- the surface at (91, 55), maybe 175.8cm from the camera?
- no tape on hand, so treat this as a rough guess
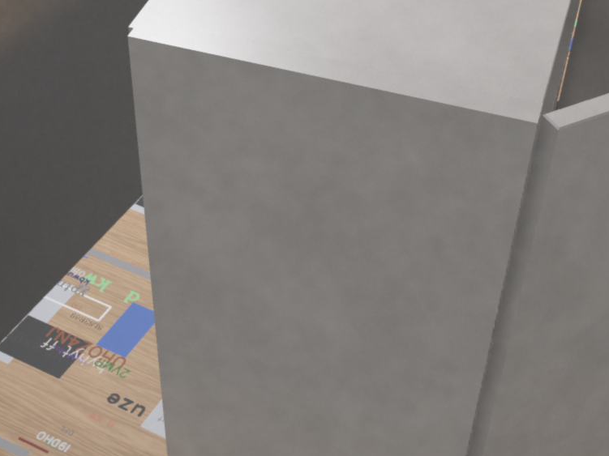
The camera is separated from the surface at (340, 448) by 82cm.
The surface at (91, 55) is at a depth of 144.7cm.
